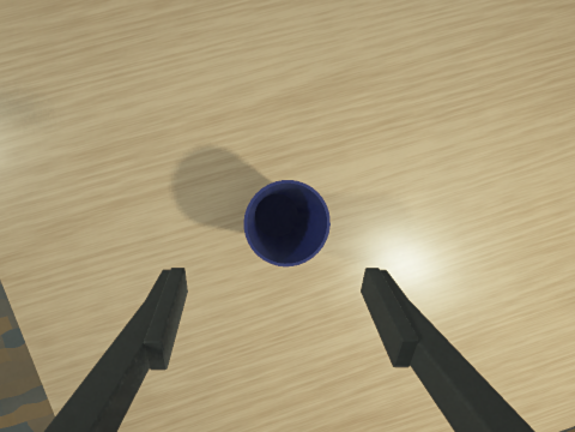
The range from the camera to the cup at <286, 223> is 370 mm.
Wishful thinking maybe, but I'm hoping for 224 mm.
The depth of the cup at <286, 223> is 370 mm.
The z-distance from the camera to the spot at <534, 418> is 458 mm.
